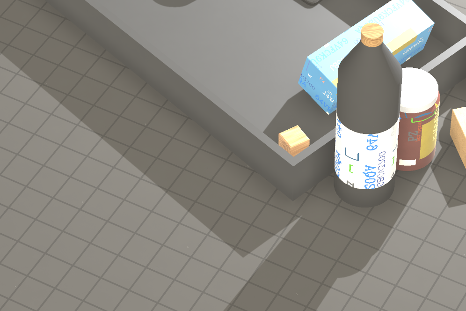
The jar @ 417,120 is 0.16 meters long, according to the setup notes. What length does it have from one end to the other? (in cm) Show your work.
Actual size = 16.0 cm (as stated)
Answer: 16.0 cm
